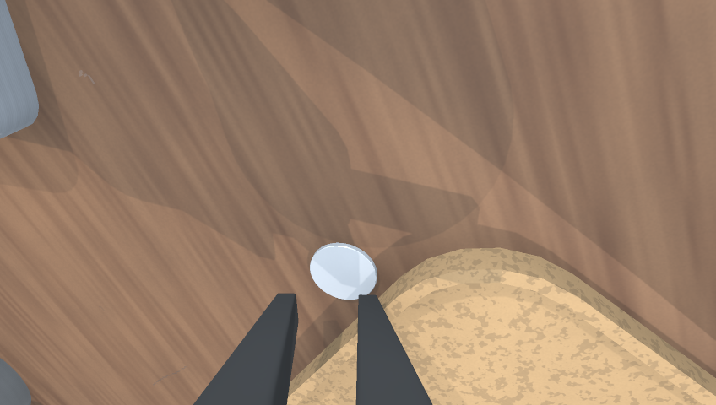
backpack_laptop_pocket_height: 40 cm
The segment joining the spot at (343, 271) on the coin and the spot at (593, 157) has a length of 8.1 cm.
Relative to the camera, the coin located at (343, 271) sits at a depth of 15.2 cm.
